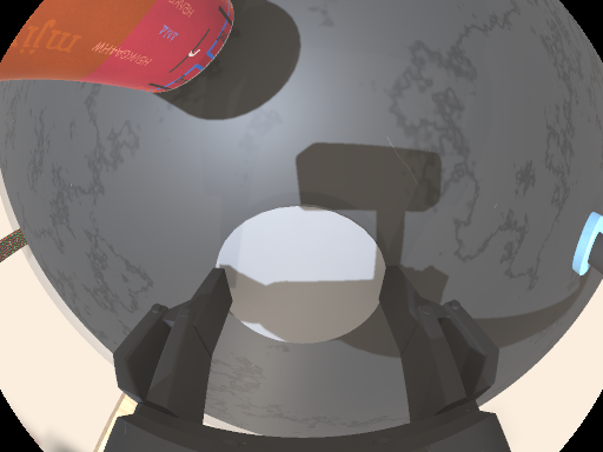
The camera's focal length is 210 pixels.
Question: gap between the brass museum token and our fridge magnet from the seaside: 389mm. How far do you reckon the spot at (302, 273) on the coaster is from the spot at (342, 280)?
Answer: ~22mm

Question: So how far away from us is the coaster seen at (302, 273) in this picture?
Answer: ~109mm

